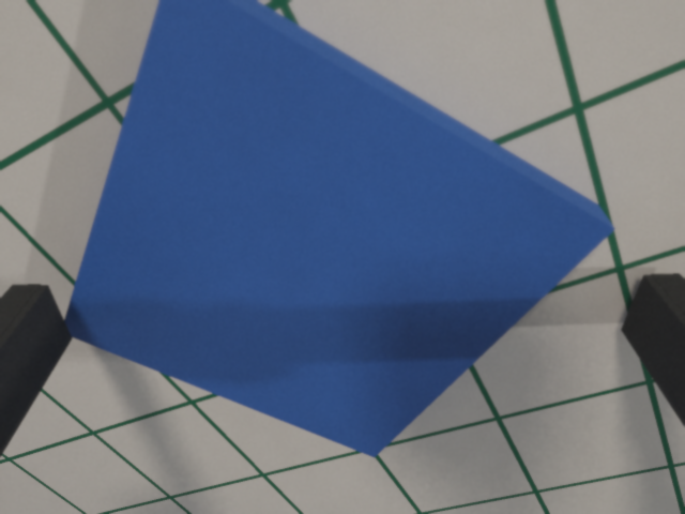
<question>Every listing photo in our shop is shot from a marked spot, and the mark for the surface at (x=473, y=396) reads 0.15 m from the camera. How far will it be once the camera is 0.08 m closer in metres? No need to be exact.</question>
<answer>0.07</answer>
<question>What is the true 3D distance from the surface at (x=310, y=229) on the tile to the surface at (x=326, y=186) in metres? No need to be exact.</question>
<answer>0.01</answer>
